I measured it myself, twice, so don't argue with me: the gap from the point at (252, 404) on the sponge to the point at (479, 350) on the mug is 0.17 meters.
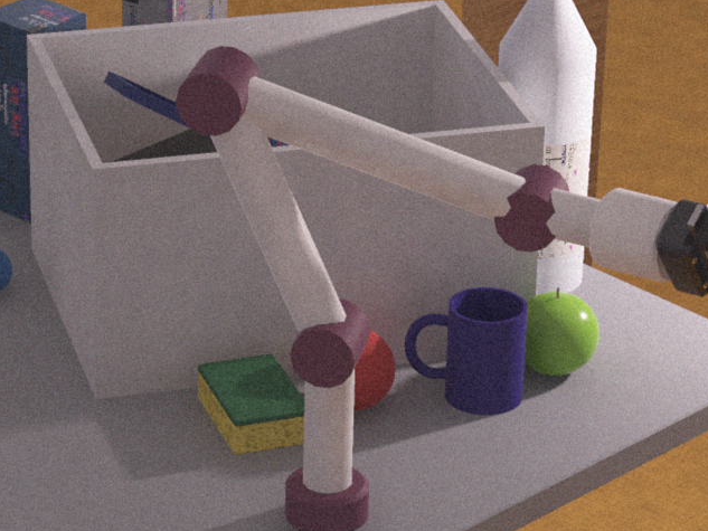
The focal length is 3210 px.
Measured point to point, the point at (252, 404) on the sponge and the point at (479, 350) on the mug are 0.17 meters apart.
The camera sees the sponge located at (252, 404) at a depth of 2.3 meters.
